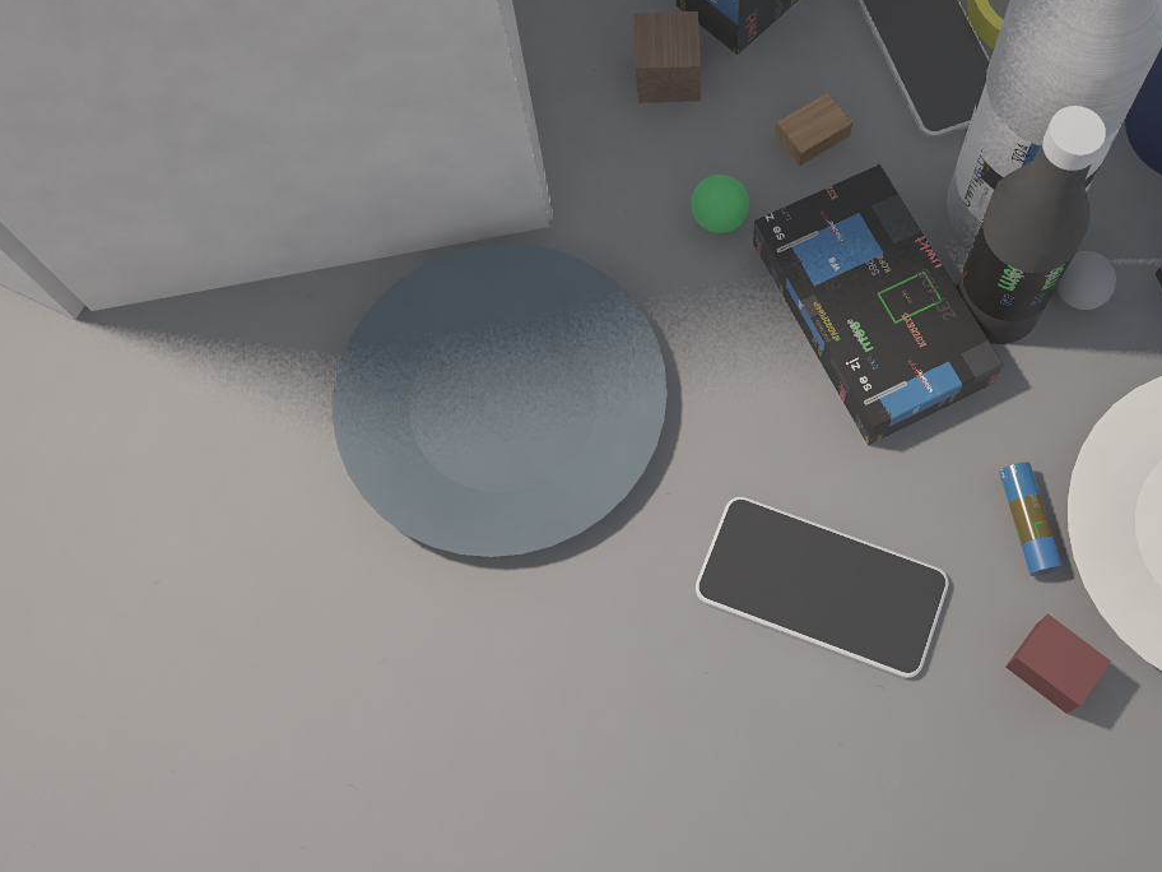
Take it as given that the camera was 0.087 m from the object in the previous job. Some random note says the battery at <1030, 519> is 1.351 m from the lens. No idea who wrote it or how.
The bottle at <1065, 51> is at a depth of 0.766 m.
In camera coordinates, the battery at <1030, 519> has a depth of 0.901 m.
